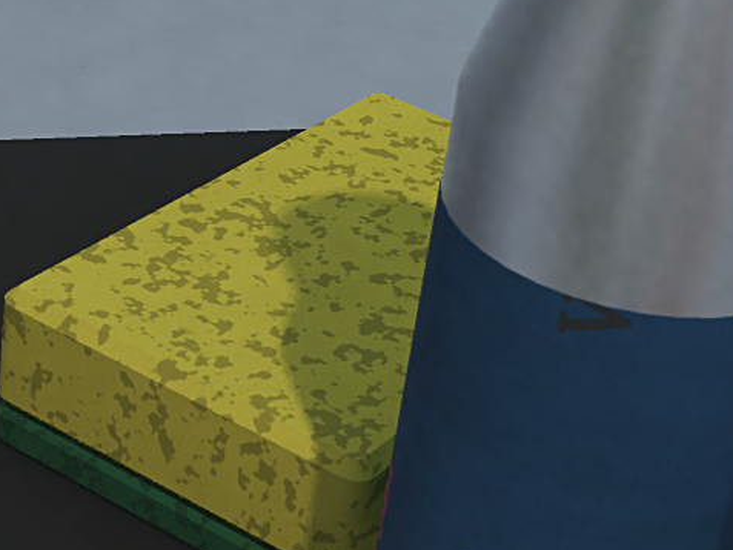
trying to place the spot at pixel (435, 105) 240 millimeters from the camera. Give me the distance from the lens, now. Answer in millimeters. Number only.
1974

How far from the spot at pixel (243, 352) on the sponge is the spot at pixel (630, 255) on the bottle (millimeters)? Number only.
92

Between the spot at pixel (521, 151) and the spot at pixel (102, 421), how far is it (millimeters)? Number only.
103

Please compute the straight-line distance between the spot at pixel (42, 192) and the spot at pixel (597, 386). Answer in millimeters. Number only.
175

